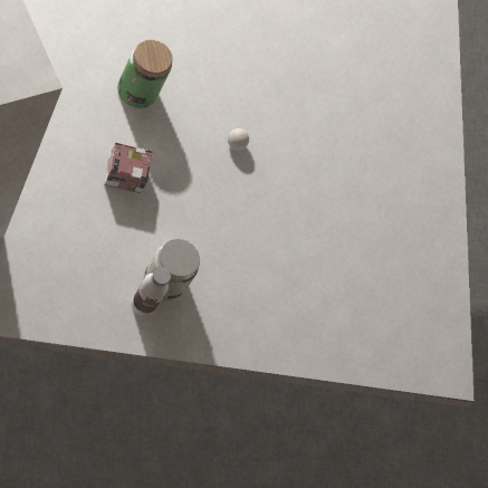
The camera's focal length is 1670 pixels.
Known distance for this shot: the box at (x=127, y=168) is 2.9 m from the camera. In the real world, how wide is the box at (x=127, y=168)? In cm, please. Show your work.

Distance from the camera ~ 290.0 cm (given)
Endpoints: (107, 163), (148, 172)
Span in pixels = sqrt((148 - 107)**2 + (172 - 163)**2) = 42 px
Physical span = distance from the camera * span in pixels / focal length = 290.0 * 42 / 1670 = 7.3 cm
